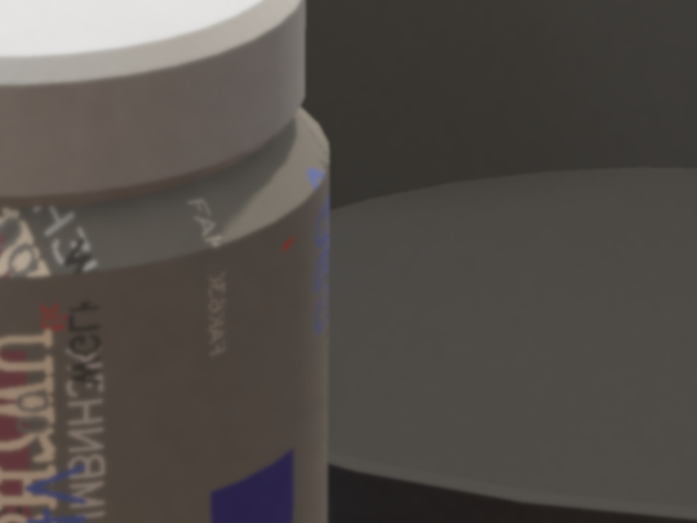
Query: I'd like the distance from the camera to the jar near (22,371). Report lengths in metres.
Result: 0.354 m
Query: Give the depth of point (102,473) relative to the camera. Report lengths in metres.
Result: 0.359 m
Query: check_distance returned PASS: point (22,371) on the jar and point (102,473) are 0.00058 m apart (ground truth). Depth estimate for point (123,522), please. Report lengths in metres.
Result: 0.362 m
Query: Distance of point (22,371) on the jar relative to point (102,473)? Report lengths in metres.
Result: It looks closer to 0.014 m, so I'd double-check that 0.00058 m.
